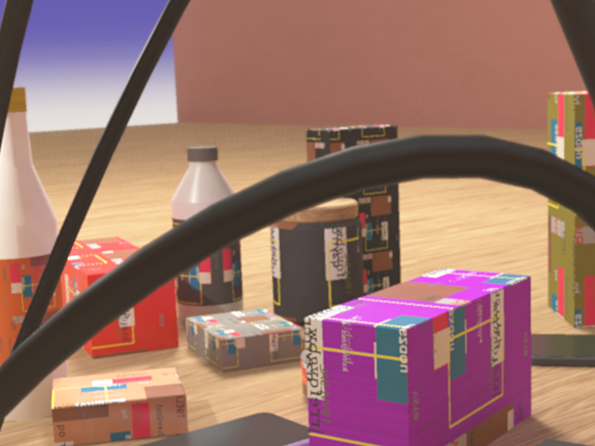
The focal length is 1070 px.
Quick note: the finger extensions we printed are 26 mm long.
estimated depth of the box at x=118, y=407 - 693 mm
